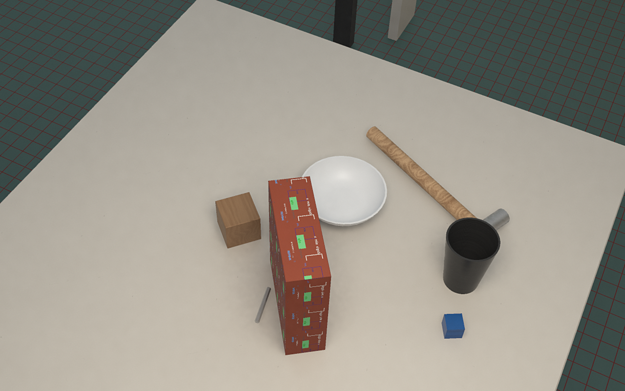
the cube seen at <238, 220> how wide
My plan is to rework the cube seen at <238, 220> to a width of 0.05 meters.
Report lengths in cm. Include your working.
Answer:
Depth ≈ 129.1 cm
Edges: (219, 225), (258, 214)
Apparent size = √((258 − 219)² + (225 − 214)²) = 41 px
Focal length ≈ 810 px
Real size = depth × apparent size / focal length = 129.1 × 41 / 810 = 6.5 cm
